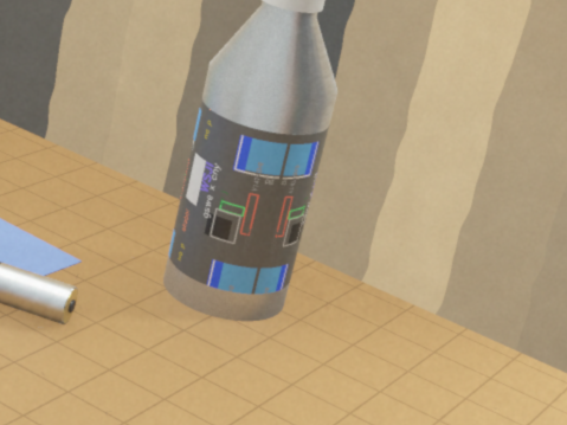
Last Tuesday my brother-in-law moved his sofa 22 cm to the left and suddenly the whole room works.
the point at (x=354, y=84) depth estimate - 105.1 cm
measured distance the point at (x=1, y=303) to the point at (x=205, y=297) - 10 cm
